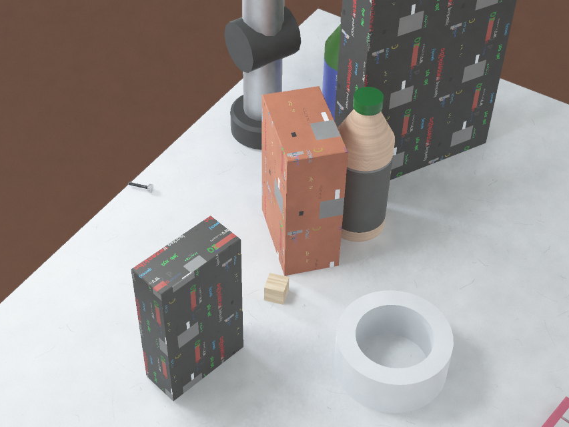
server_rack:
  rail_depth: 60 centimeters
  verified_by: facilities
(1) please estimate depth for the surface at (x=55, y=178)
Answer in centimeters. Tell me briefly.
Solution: Relative to the camera, the surface at (x=55, y=178) sits at a depth of 243.9 cm.
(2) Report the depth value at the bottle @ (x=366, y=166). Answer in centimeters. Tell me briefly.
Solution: The distance between the lens and the bottle @ (x=366, y=166) is 103.9 cm.
